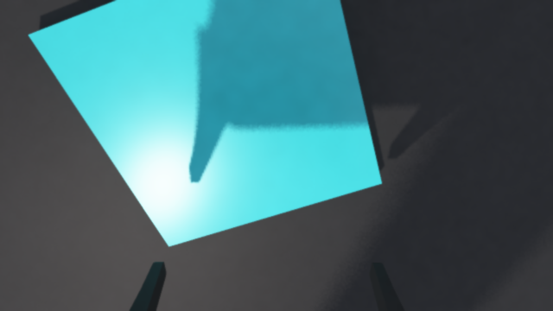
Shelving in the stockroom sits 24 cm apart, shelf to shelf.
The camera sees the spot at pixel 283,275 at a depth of 16.6 cm.
